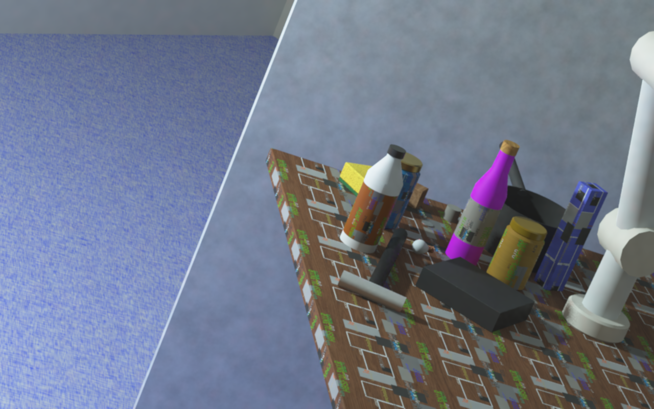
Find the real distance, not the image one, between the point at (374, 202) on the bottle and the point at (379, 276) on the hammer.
Looks like 17 centimeters.
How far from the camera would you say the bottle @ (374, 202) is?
Depth: 354 centimeters.
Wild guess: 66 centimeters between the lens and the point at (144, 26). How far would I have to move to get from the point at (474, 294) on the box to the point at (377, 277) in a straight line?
It's about 18 centimeters.
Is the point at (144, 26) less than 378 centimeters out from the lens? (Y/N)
N
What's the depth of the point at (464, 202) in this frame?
Somewhere near 422 centimeters.
